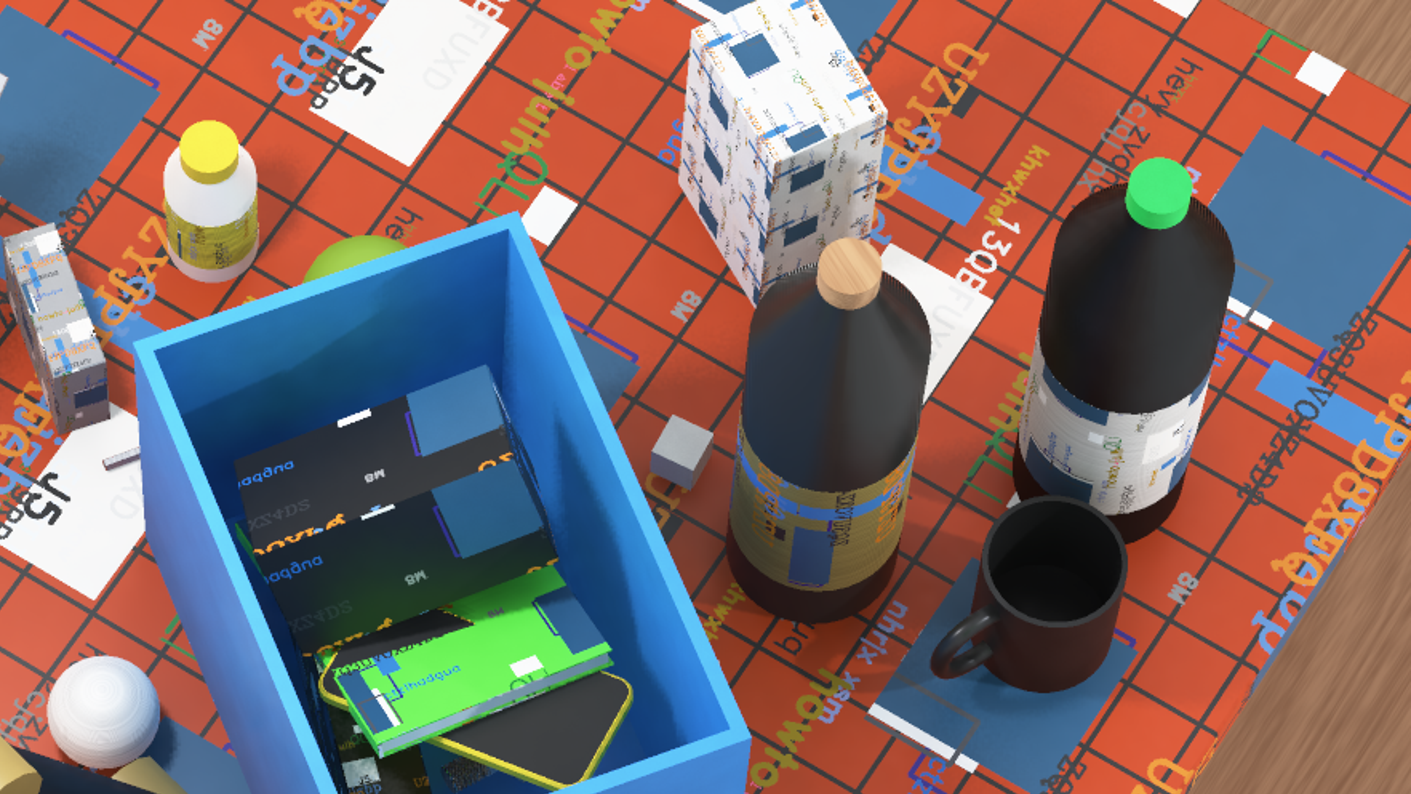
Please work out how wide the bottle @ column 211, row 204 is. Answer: It's about 0.05 m across.
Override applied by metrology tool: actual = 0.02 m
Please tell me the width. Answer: Based on your figure, 0.02 m.
